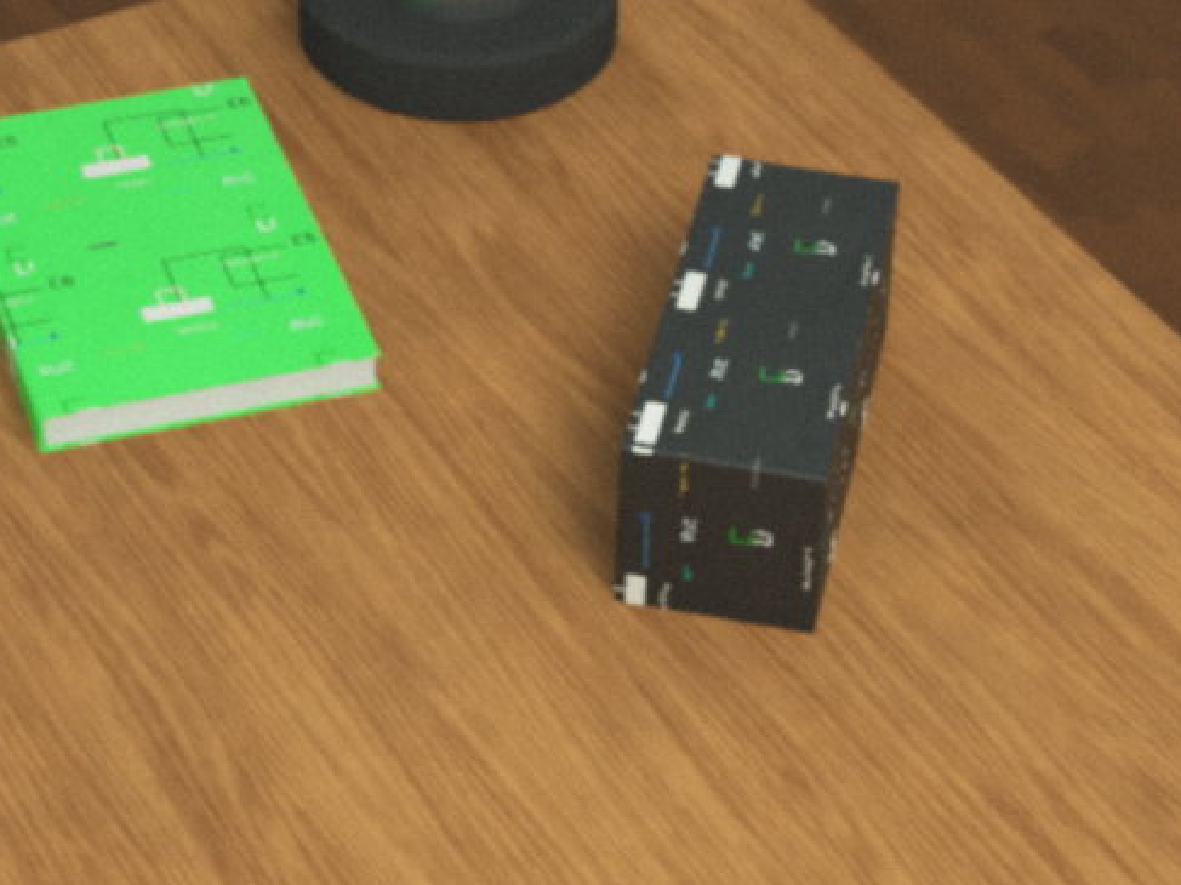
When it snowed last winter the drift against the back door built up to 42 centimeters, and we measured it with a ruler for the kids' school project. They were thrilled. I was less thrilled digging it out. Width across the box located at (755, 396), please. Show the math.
Distance ≈ 146.2 cm
Edges: (647, 365), (864, 417)
Apparent size = √((864 − 647)² + (417 − 365)²) = 223 px
Focal length ≈ 4040 px
Physical size = distance × apparent size ÷ focal length = 146.2 × 223 ÷ 4040 = 8.1 cm
